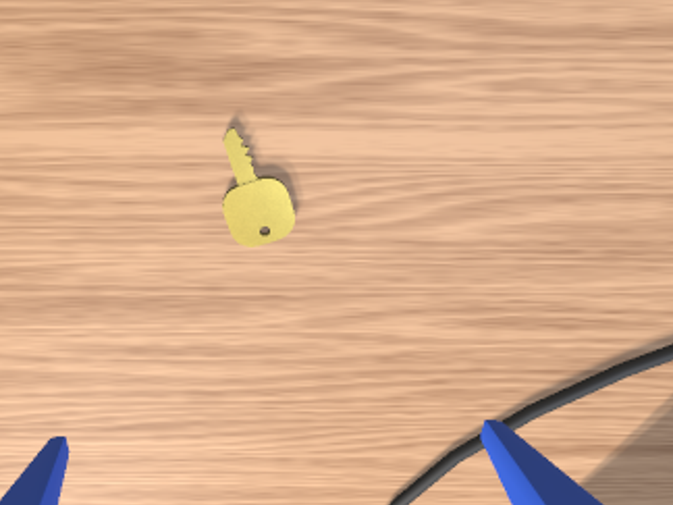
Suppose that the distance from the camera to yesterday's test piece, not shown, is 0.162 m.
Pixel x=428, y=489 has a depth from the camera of 0.29 m.
